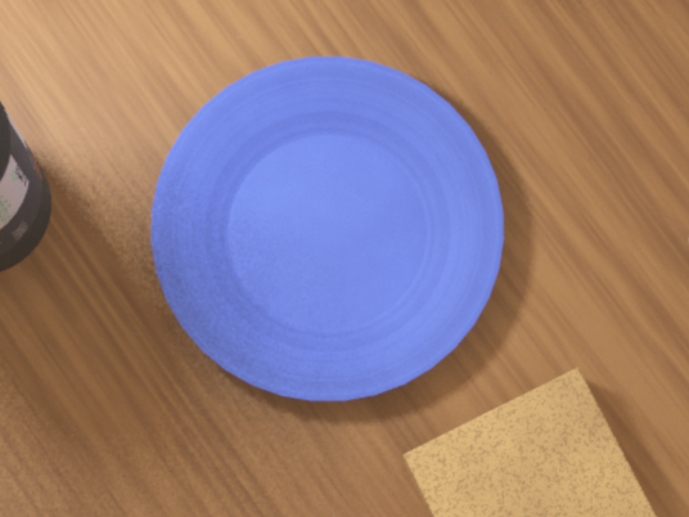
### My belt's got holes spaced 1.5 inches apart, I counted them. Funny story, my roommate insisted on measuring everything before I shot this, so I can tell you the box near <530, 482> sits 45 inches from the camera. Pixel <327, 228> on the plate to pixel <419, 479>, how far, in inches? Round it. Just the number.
6

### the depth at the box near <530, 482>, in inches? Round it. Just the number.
45

